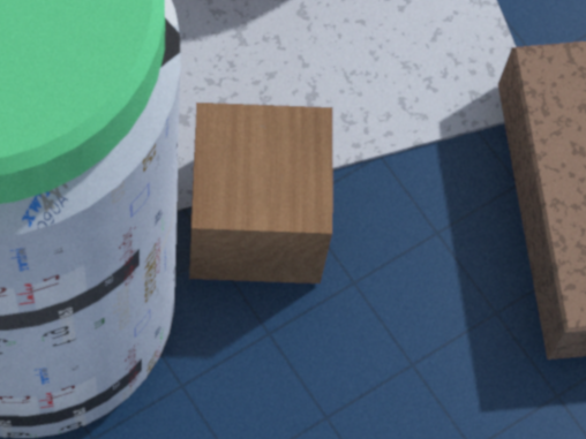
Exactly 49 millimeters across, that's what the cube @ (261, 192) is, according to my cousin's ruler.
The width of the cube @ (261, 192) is 49 millimeters.
